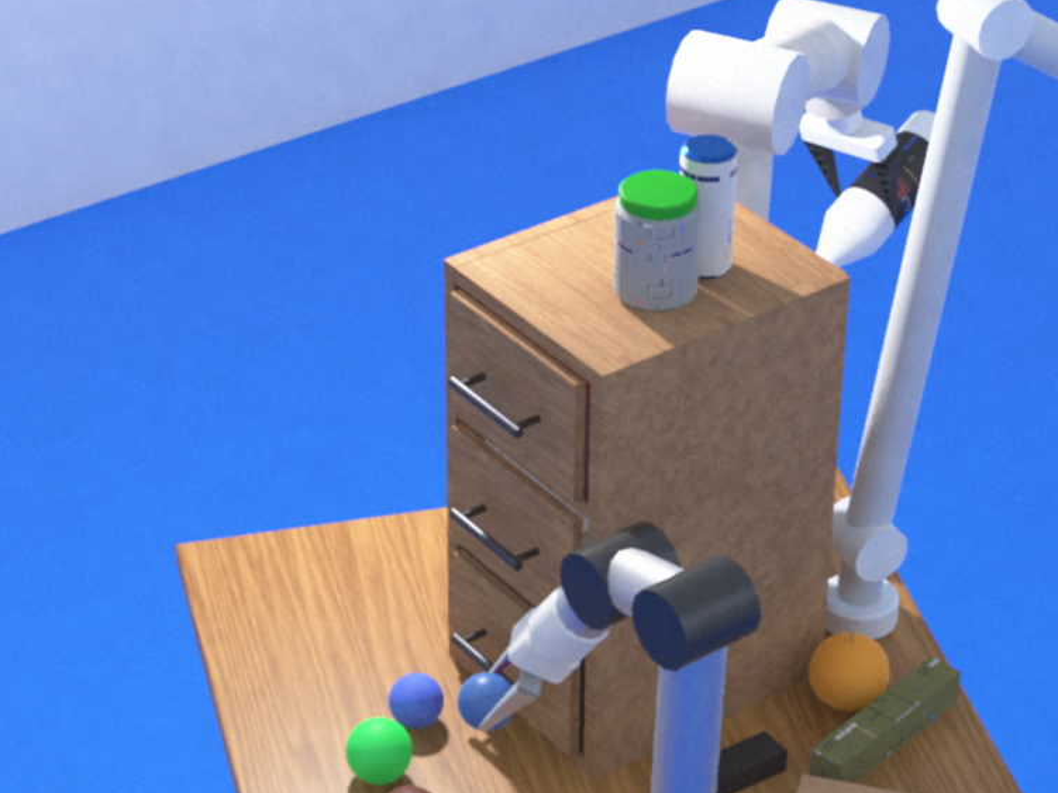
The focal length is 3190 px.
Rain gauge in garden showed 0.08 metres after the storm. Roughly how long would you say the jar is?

0.13 metres

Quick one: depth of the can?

3.01 metres

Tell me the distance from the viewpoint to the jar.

2.97 metres

